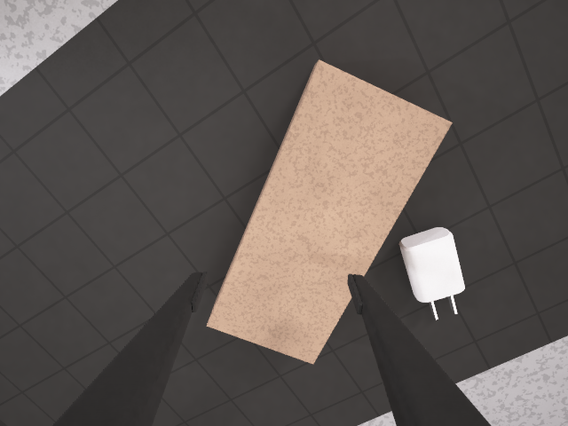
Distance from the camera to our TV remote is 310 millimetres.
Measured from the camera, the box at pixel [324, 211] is 180 millimetres away.
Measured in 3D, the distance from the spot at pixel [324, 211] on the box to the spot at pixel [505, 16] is 139 millimetres.
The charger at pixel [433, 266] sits 205 millimetres from the camera.
